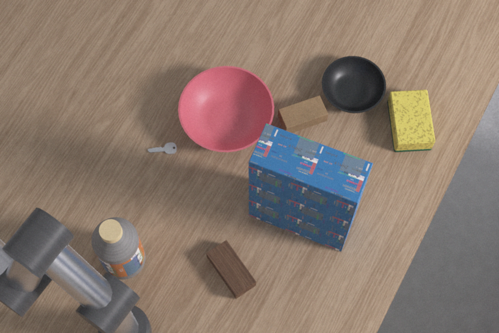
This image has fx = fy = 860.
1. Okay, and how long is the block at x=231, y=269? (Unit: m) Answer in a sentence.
That's around 0.08m.
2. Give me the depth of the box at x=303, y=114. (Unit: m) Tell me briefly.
Close to 1.34m.
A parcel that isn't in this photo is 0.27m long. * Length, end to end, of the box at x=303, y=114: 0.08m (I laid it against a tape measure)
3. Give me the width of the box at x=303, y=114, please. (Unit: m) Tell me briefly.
0.04m
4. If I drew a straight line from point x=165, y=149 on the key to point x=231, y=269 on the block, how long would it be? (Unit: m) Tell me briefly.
Straight line: 0.24m.
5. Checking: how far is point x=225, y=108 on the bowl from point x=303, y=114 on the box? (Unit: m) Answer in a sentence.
It comes to 0.13m.
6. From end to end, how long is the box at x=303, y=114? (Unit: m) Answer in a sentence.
The answer is 0.08m.
